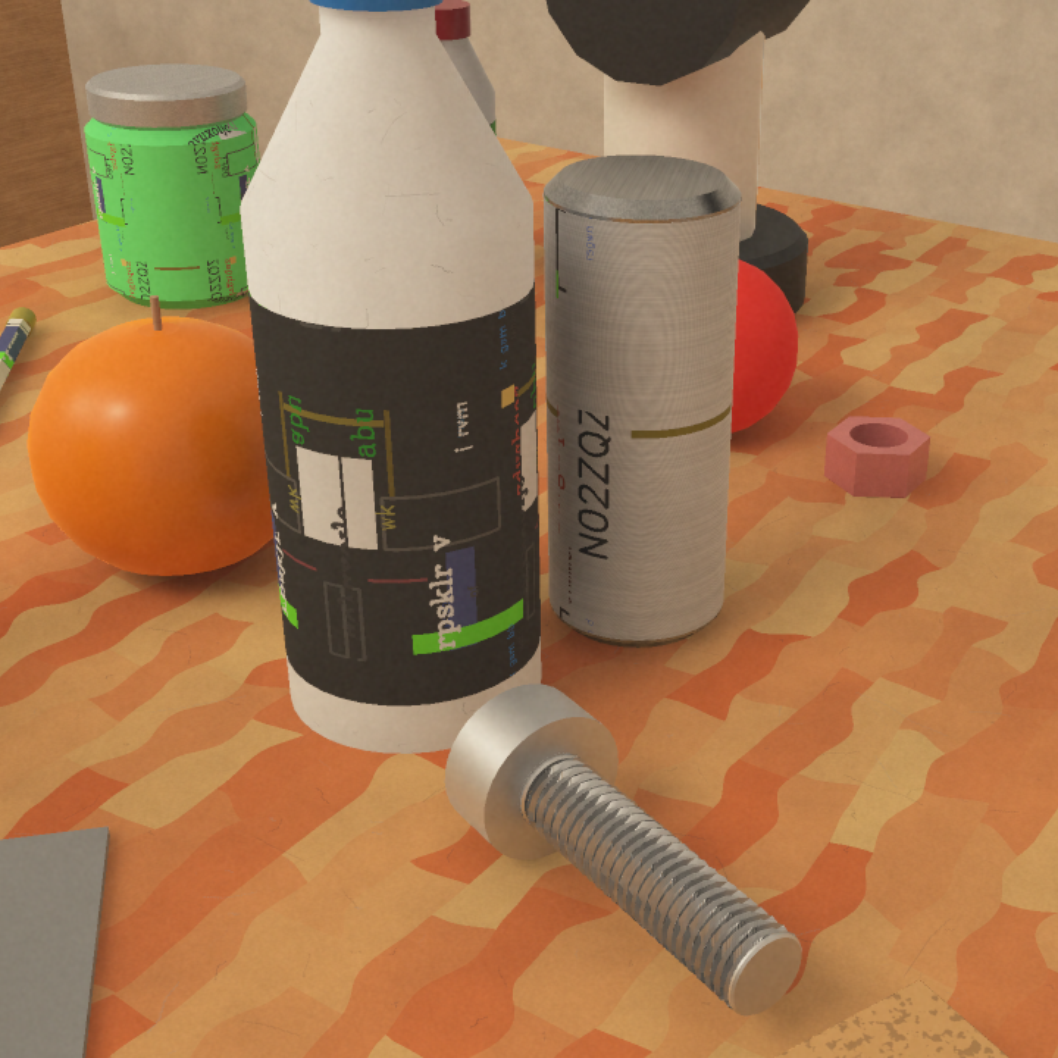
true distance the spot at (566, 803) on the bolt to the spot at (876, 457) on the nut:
23.2 cm.
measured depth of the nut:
55.5 cm.
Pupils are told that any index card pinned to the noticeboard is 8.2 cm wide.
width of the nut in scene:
3.6 cm.
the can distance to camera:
42.7 cm.
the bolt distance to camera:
36 cm.
